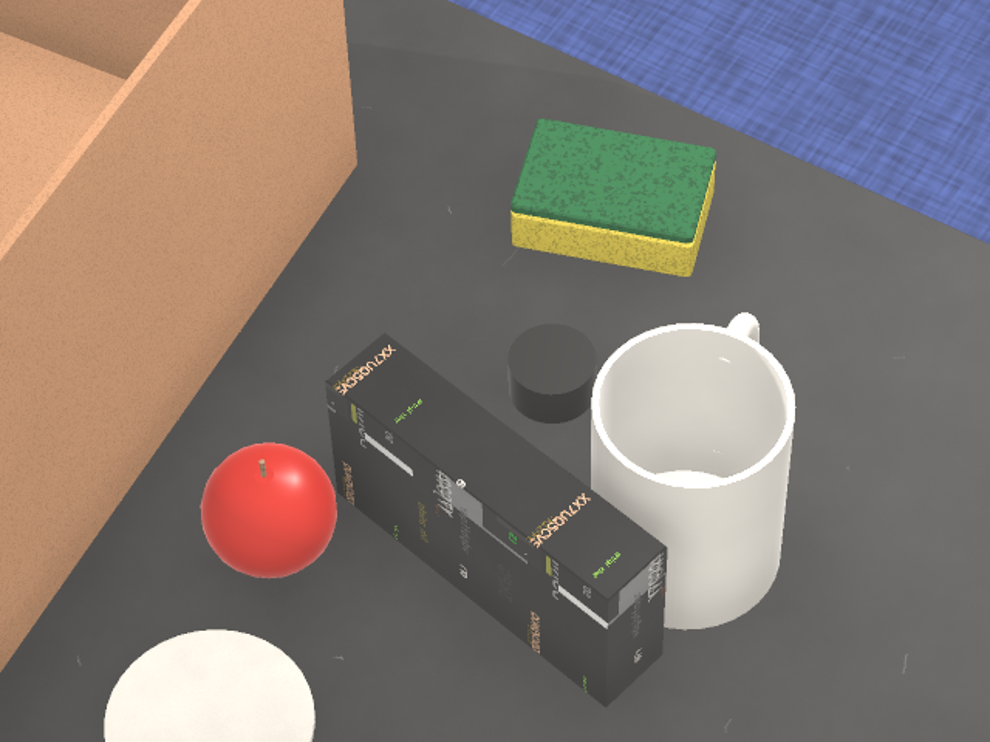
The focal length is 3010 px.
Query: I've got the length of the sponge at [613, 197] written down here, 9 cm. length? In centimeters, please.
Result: 9
